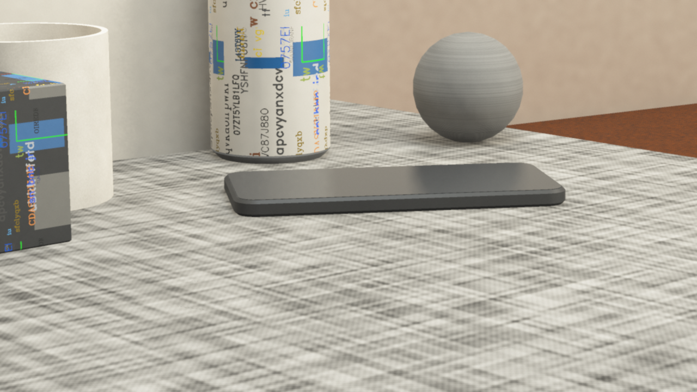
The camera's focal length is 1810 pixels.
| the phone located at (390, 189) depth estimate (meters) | 0.863 |
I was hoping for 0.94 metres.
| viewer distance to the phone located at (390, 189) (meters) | 0.863 |
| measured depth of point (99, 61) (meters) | 0.866 |
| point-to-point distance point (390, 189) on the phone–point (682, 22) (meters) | 4.729 |
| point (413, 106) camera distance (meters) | 4.96 |
